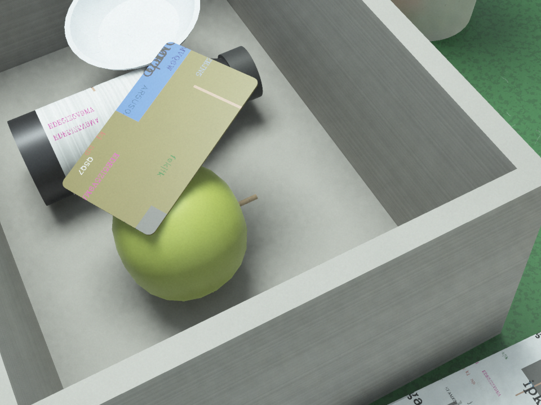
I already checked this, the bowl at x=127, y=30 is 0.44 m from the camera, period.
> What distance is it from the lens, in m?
0.44 m.
